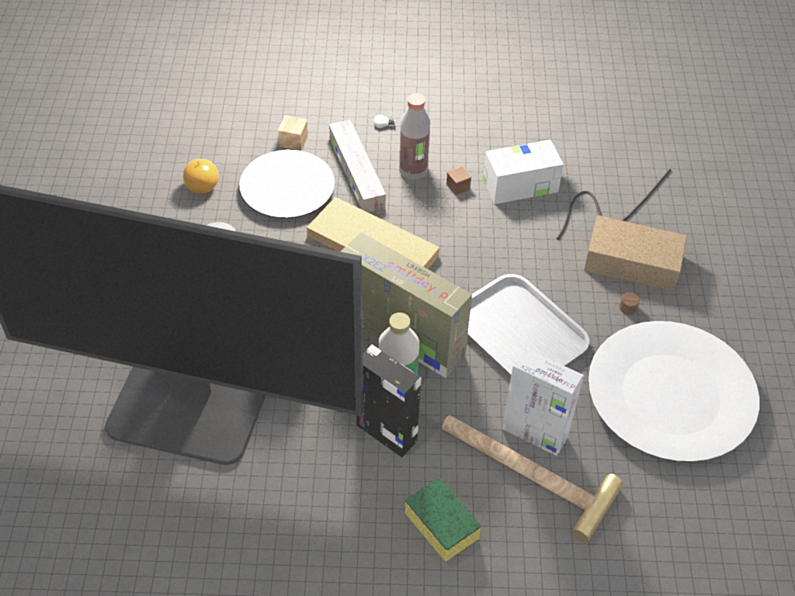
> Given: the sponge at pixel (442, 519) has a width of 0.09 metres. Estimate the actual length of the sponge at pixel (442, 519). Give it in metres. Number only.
0.13
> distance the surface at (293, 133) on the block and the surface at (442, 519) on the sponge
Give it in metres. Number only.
1.08
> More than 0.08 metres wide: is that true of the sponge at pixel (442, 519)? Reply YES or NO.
YES.
